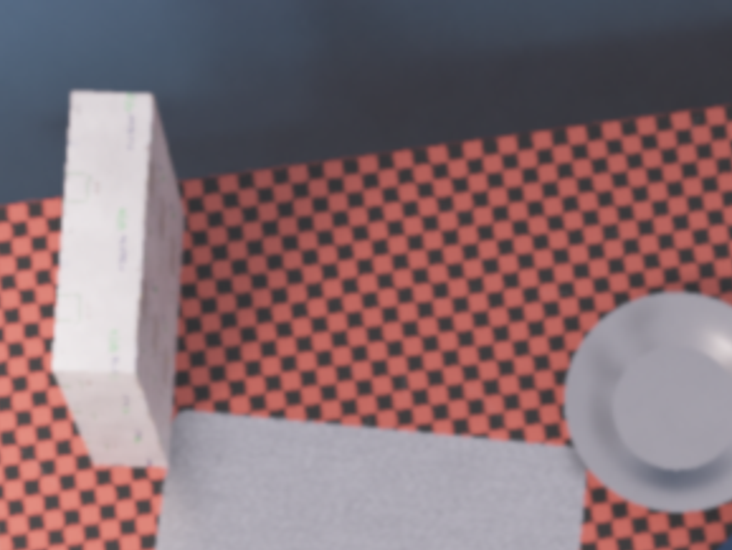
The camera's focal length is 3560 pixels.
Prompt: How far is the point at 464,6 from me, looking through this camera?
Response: About 2.88 m.

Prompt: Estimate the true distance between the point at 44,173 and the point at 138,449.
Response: I'd say 0.47 m.

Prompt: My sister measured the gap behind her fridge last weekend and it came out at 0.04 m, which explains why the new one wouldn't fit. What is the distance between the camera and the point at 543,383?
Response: It's roughly 2.77 m from the lens.

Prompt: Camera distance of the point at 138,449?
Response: Roughly 2.71 m from the viewpoint.

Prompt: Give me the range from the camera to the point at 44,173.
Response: 3.12 m, roughly.

